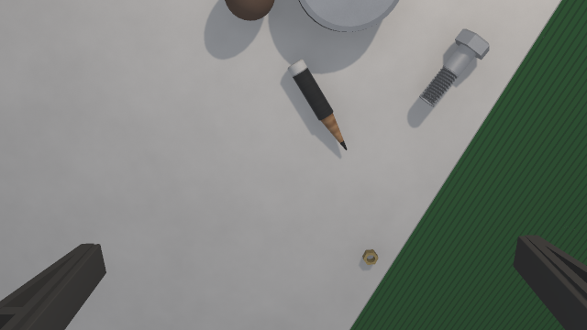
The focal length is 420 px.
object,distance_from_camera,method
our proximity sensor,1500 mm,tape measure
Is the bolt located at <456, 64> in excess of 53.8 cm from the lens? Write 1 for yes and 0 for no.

0

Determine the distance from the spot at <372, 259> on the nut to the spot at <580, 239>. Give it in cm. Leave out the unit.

104.8

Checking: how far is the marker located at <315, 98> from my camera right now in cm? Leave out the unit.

35.7

